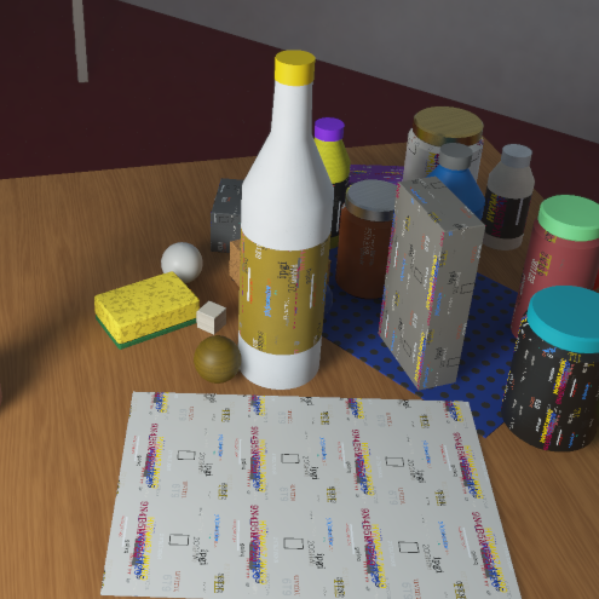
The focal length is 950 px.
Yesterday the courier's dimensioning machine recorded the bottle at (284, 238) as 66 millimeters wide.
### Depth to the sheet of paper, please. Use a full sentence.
Relative to the camera, the sheet of paper sits at a depth of 669 millimeters.

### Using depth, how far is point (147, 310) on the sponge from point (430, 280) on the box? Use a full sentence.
Measured point to point, point (147, 310) on the sponge and point (430, 280) on the box are 243 millimeters apart.

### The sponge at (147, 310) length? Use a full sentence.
The span of the sponge at (147, 310) along its longest direction is 84 millimeters.

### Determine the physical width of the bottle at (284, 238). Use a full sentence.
The width across the bottle at (284, 238) works out to 66 millimeters.

